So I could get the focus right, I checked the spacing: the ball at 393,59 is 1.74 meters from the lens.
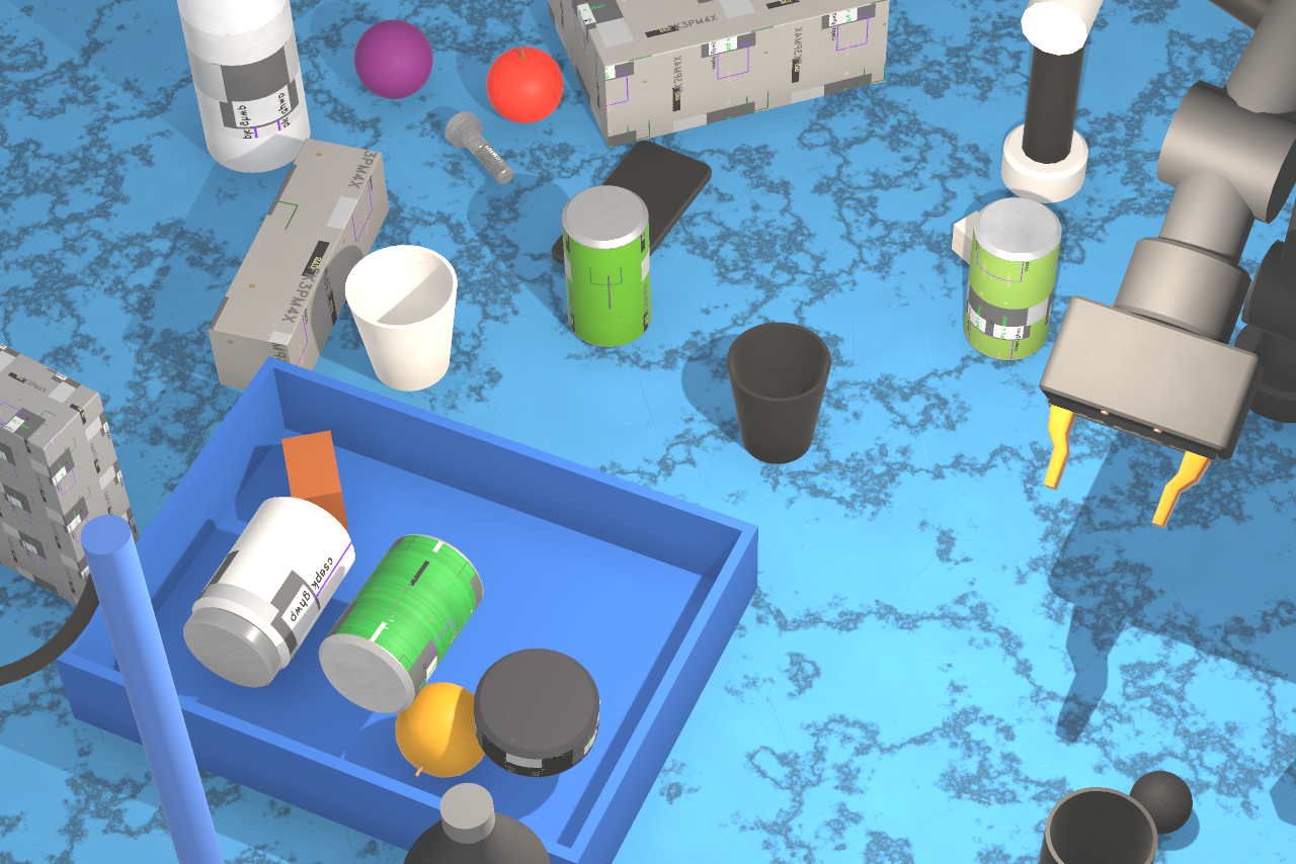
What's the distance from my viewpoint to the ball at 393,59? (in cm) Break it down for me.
Depth = 174.0 cm (from the question)
So the depth is 174.0 cm.
